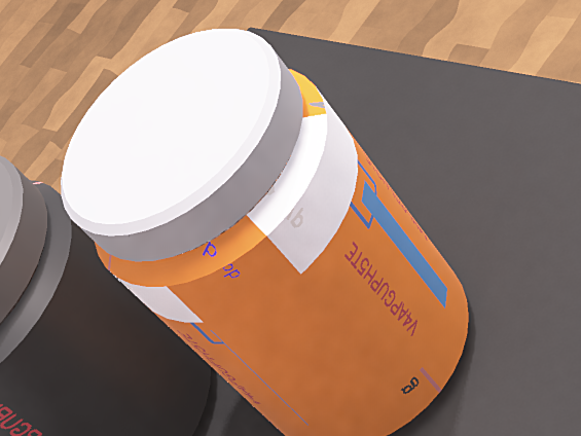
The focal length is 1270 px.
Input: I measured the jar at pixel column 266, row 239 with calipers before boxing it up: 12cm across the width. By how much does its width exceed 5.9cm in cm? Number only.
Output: 6.1
